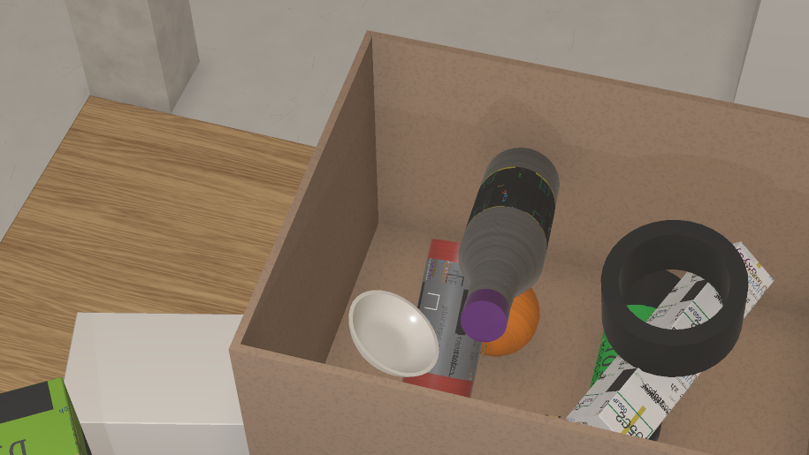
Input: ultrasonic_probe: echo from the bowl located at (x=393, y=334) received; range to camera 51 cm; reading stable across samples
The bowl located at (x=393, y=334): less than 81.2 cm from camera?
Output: Yep
